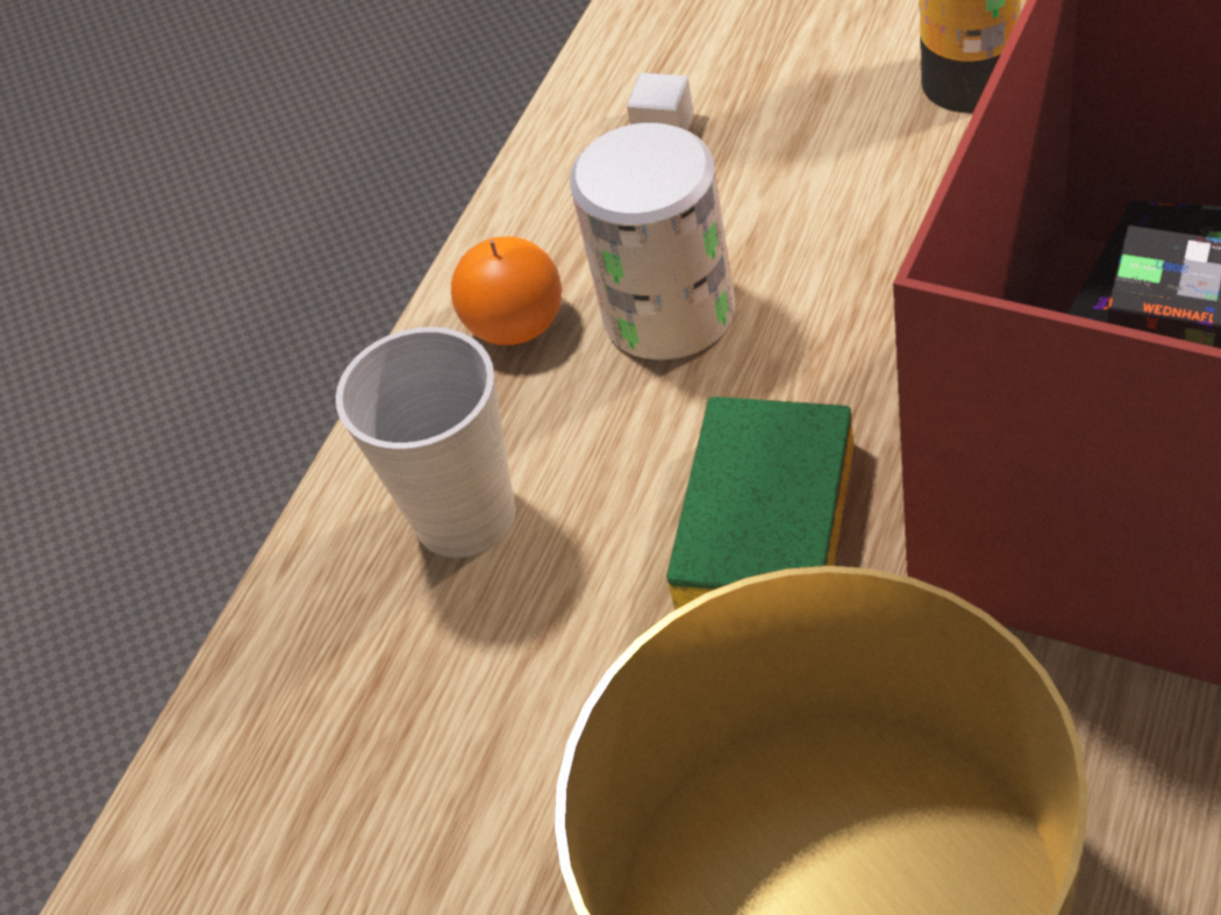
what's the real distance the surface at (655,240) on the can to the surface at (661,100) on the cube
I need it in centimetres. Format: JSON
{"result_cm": 19.2}
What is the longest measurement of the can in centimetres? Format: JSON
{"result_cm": 12.5}
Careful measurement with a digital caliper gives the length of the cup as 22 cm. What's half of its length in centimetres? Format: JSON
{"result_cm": 11}
